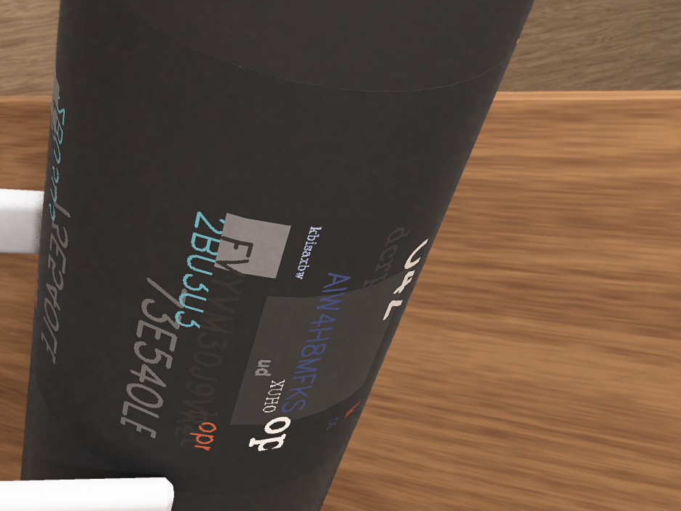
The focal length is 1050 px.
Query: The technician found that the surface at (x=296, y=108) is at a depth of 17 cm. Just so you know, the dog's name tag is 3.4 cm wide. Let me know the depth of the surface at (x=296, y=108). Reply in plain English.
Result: I'll go with the given 17 cm.
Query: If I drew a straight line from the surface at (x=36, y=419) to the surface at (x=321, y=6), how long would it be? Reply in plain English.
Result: Straight line: 15 cm.
